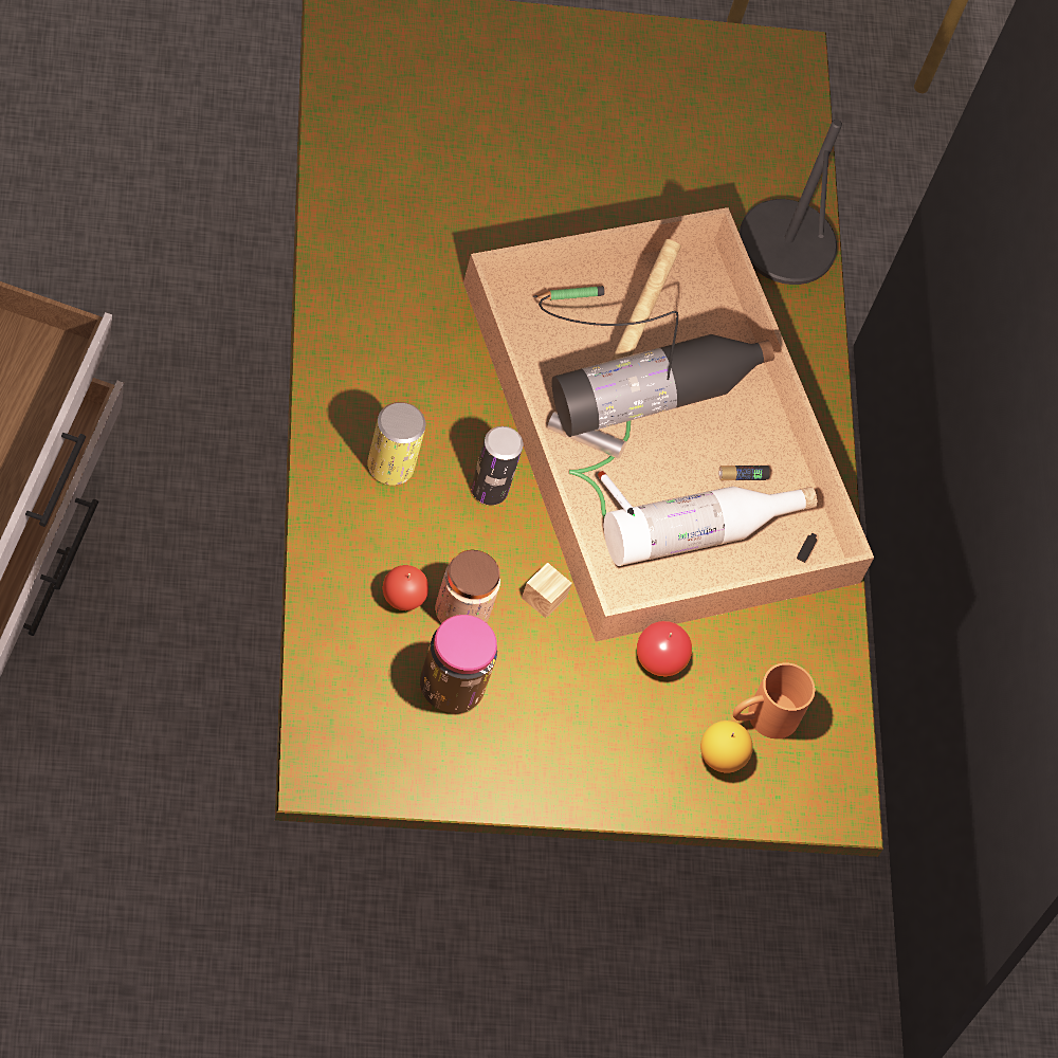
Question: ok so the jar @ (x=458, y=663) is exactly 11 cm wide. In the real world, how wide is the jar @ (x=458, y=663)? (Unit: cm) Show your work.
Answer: Real span ≈ 11.0 cm (your figure)
So the width is 11.0 cm.
